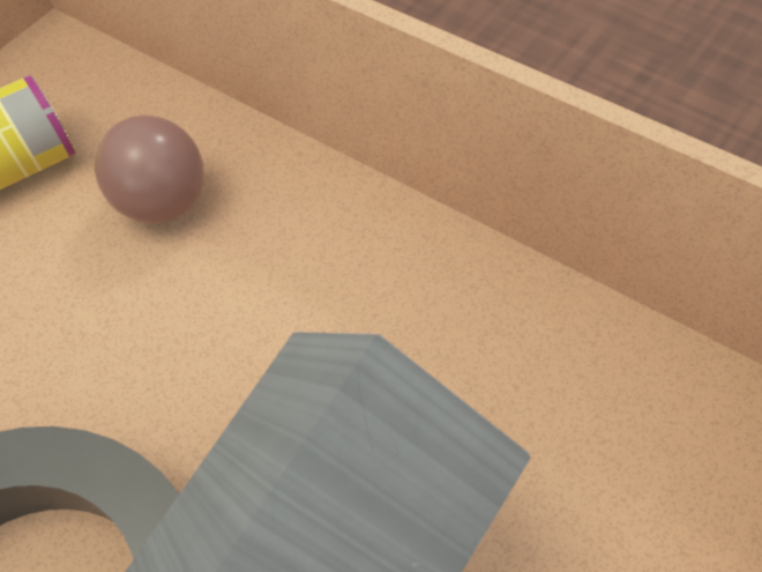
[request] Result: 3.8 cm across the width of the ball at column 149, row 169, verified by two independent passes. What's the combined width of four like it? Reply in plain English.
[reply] Going by the figure you gave, it's 15.2 cm.
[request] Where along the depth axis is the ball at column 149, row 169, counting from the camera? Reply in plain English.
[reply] The depth at the ball at column 149, row 169 is 26.8 cm.
